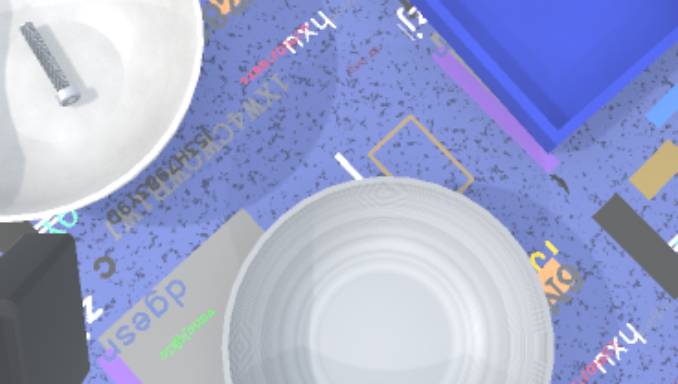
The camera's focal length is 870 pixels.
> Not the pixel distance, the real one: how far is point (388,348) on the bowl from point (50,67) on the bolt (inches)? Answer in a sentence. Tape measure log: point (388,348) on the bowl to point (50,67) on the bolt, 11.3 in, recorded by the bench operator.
It's 11.3 in.
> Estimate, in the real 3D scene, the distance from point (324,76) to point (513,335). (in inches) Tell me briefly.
8.4 in
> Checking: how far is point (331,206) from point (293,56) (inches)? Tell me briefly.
4.8 in
